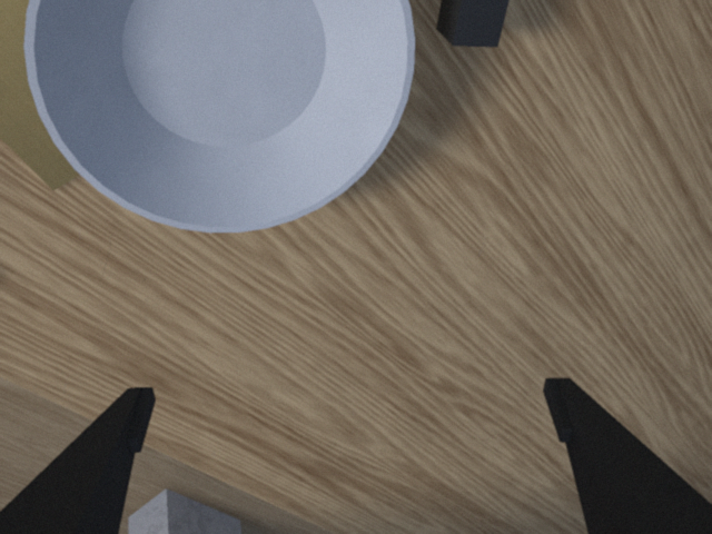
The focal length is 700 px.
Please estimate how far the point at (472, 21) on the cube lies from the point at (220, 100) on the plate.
The distance is about 10 cm.
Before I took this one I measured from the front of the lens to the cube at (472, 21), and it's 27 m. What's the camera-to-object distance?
That 27 m doesn't fit this picture. I'd estimate 27 cm.
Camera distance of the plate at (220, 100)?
28 cm or so.
